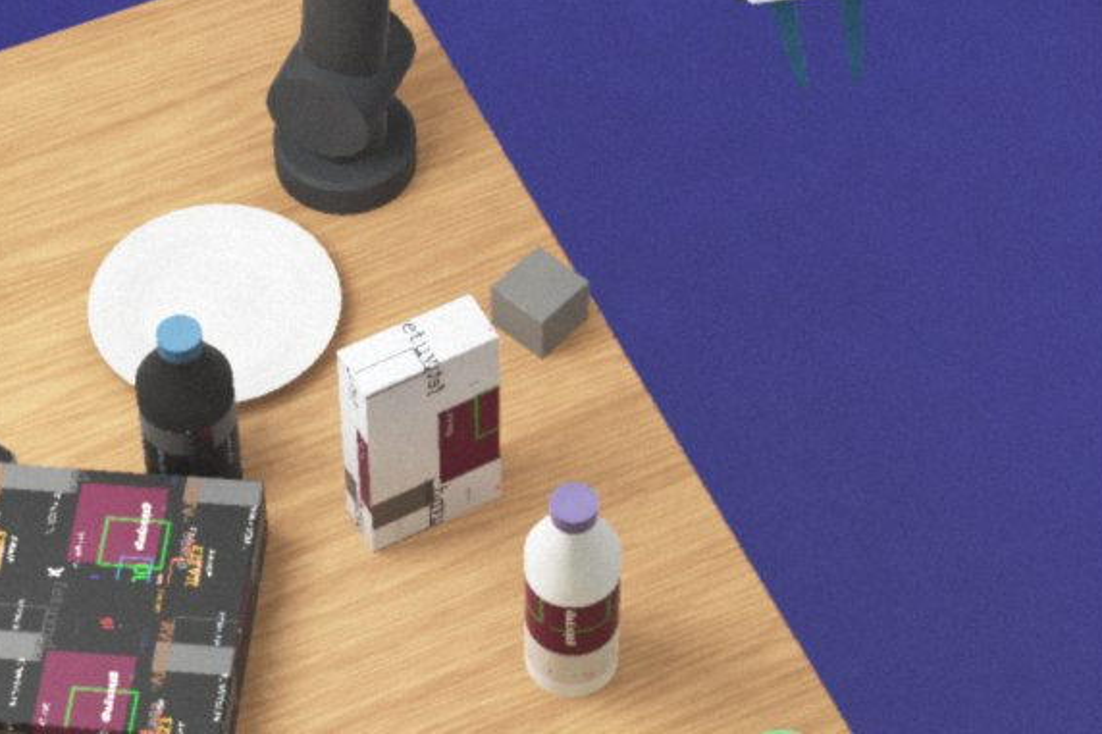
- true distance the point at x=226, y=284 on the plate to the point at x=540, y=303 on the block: 23 cm
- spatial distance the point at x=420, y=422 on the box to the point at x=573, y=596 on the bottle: 16 cm
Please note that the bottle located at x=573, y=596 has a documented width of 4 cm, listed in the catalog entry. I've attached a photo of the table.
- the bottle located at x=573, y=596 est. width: 4 cm
